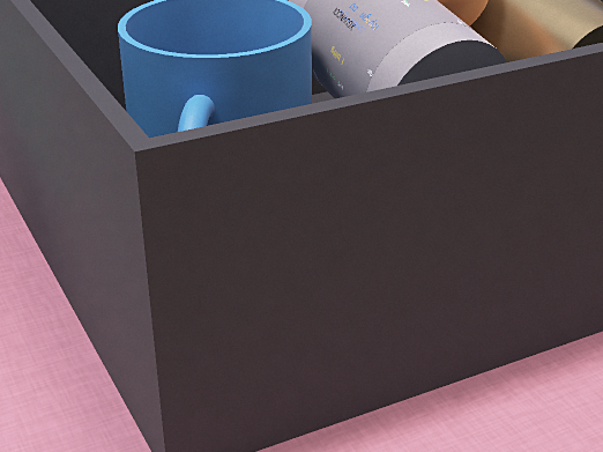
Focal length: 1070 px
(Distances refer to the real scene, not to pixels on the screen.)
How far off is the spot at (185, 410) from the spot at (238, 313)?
About 3.7cm

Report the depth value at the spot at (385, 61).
About 41.1cm

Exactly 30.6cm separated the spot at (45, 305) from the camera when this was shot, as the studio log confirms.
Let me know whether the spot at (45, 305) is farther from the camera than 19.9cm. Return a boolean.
True

